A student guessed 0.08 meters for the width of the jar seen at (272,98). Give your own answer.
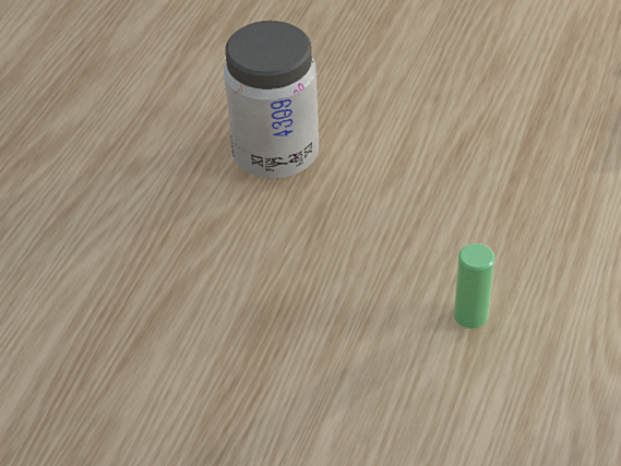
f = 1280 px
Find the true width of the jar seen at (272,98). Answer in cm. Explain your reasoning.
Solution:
Depth ≈ 84.7 cm
Endpoints: (227, 101), (316, 97)
Size in the image = √((316 − 227)² + (101 − 97)²) = 89 px
Real size = depth × size in the image ÷ focal length = 84.7 × 89 ÷ 1280 = 5.9 cm
